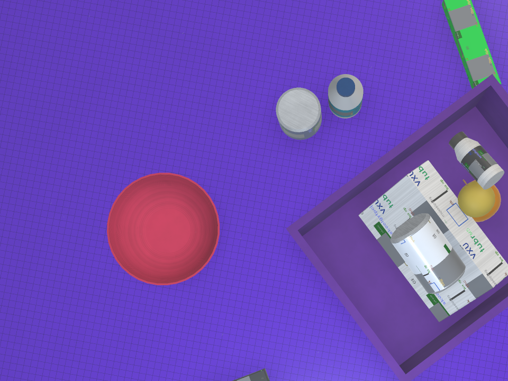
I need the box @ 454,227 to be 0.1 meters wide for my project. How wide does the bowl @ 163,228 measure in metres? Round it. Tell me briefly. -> Just about 0.2 meters.
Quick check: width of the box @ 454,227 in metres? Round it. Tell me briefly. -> Maybe 0.2 meters.
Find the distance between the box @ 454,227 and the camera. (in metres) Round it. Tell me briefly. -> About 2 meters.
